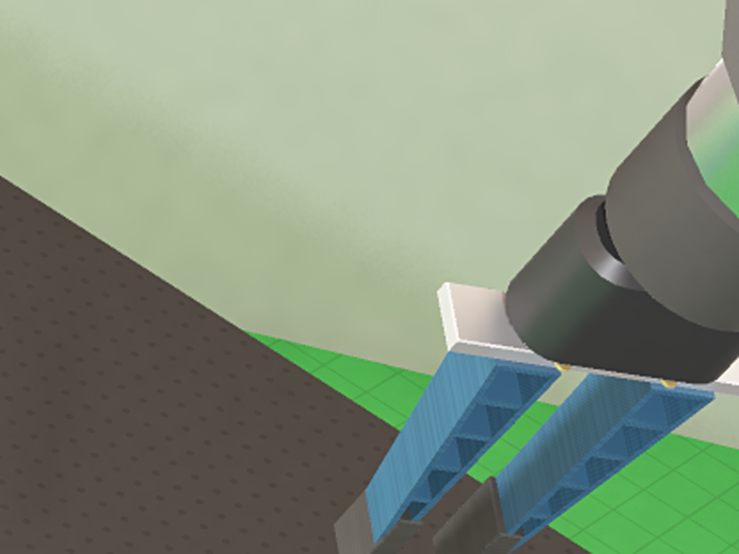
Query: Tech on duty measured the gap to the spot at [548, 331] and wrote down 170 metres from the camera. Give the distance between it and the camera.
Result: I think there's been a mix-up: it looks like 1.5 metres, not 170 metres.
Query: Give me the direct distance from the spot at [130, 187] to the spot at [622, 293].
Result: 2.53 metres.
